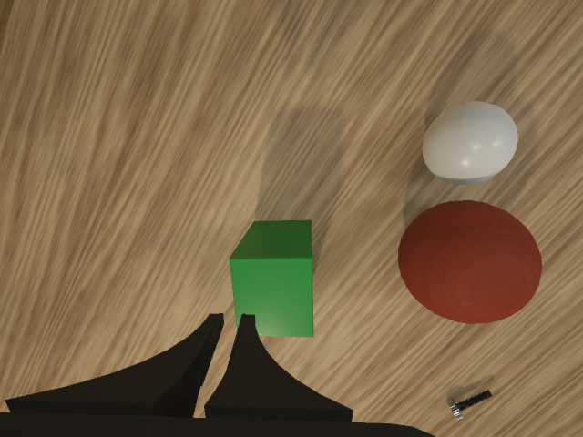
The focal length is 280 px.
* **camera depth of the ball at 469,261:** 12.6 centimetres.
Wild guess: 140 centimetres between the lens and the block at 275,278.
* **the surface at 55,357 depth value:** 23.9 centimetres.
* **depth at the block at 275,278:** 13.4 centimetres.
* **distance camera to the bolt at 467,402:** 21.4 centimetres.
